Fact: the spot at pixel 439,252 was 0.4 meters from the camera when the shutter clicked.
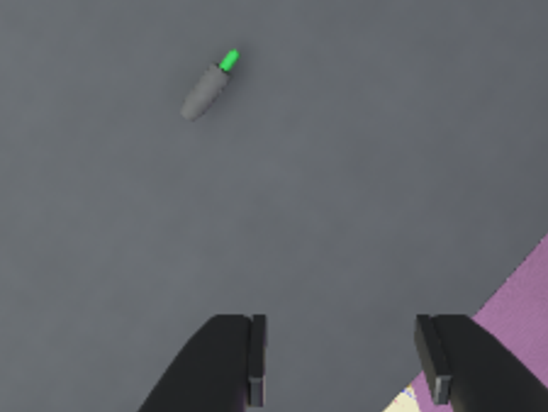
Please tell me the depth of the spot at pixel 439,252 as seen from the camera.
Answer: 0.4 meters.
